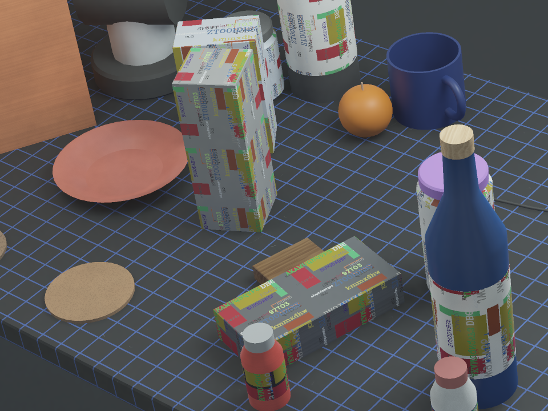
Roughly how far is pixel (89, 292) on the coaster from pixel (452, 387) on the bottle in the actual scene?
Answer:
1.6 ft
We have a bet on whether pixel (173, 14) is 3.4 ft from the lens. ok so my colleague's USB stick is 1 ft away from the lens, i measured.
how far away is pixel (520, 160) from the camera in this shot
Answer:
6.7 ft
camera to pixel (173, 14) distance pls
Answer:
7.3 ft
